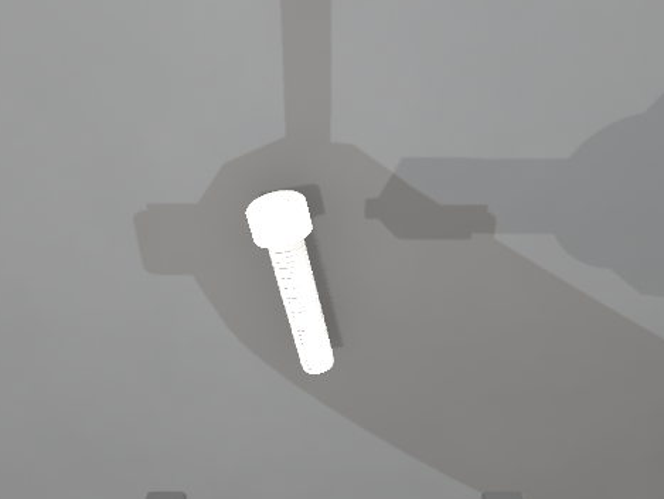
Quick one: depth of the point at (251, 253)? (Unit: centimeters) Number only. 25.3
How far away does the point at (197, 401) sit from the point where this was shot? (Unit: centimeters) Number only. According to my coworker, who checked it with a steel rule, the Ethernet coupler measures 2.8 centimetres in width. 30
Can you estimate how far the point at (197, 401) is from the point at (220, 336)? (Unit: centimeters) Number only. 4.8
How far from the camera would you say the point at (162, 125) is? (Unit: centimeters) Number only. 22.5
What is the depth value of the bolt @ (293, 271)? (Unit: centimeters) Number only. 23.4
